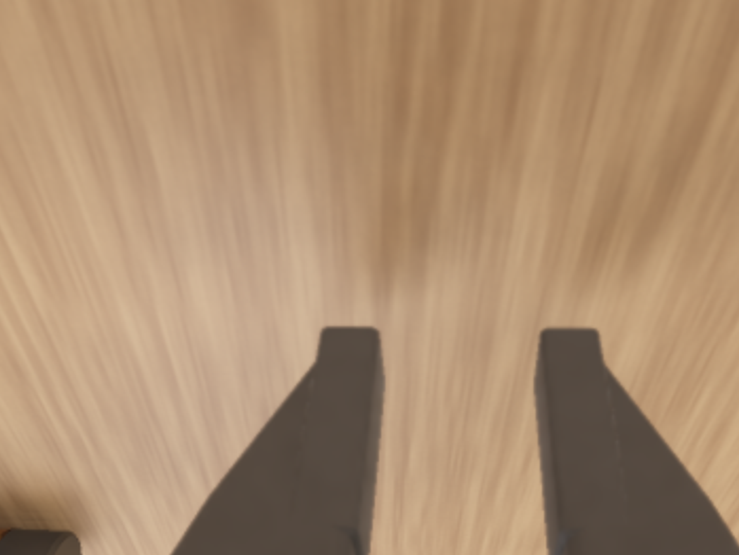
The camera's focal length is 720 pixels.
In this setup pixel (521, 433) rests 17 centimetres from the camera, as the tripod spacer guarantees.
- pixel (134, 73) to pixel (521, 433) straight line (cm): 11
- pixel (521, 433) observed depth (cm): 17
